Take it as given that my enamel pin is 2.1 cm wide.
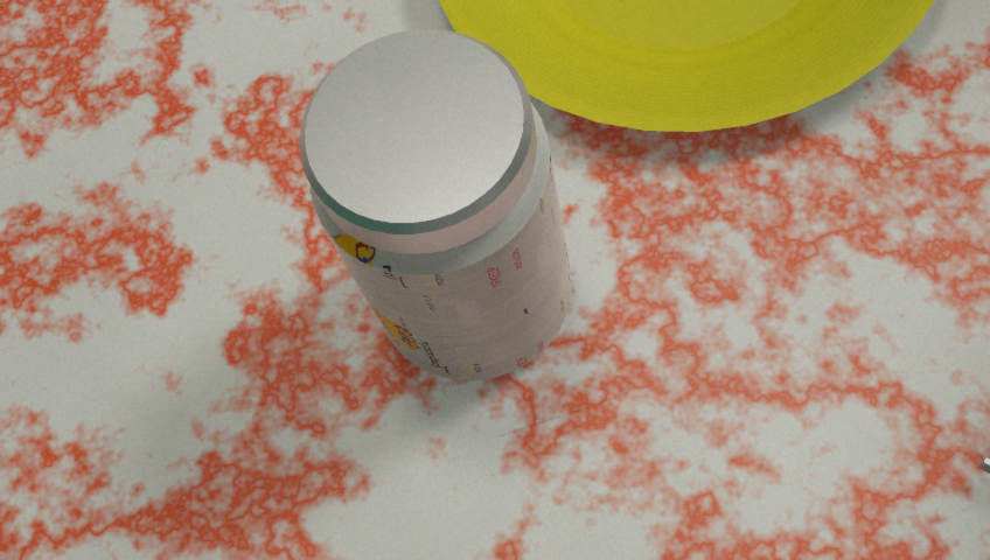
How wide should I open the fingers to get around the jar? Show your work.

Depth ≈ 29.7 cm
Opposite edges: (340, 253), (551, 155)
Span in pixels = √((551 - 340)² + (253 - 155)²) = 233 px
Focal length ≈ 1180 px
Physical span = depth × span in pixels / focal length = 29.7 × 233 / 1180 = 5.9 cm
